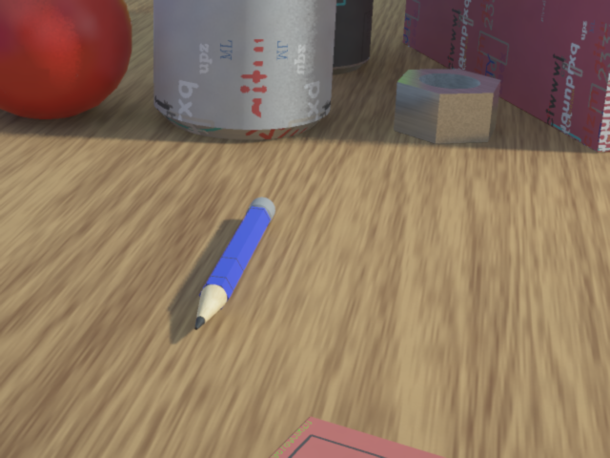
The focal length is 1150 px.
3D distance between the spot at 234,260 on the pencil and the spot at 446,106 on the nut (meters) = 0.159
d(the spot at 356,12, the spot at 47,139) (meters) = 0.174
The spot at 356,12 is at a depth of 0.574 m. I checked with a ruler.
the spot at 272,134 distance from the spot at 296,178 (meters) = 0.046
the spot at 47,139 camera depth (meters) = 0.463
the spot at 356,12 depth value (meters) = 0.574
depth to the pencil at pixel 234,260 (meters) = 0.339
